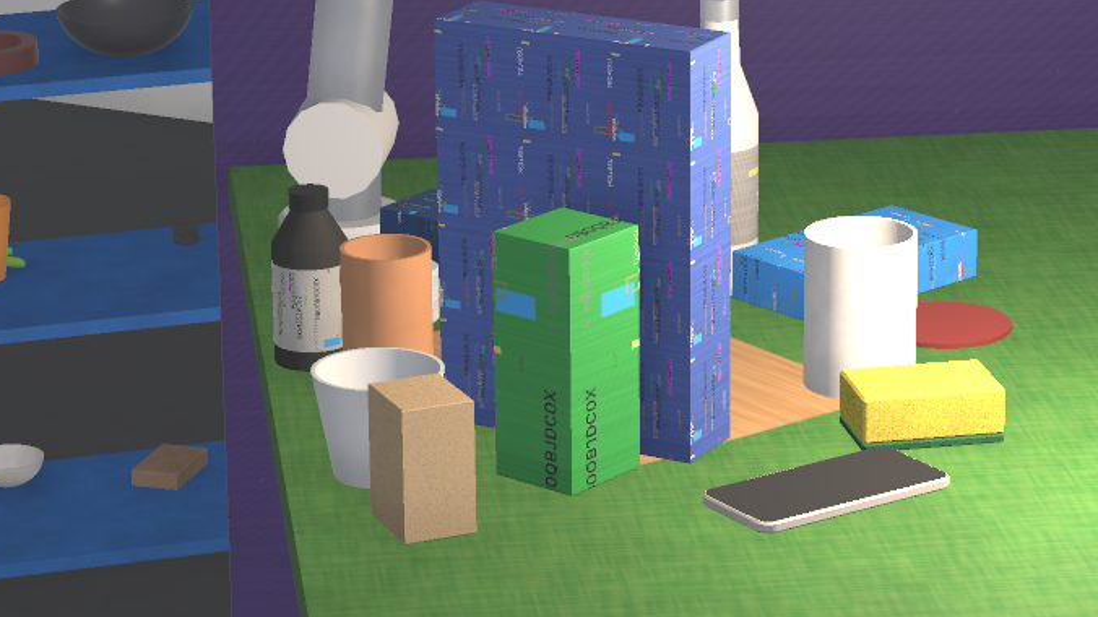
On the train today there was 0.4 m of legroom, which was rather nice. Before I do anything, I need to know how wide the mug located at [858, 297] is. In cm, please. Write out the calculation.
Depth: about 305.2 cm
Opposite edges: (804, 307), (915, 307)
Apparent size = 915 - 804 = 111 px
Focal length: about 4260 px
Real size = depth * apparent size / focal length = 305.2 * 111 / 4260 = 8.0 cm
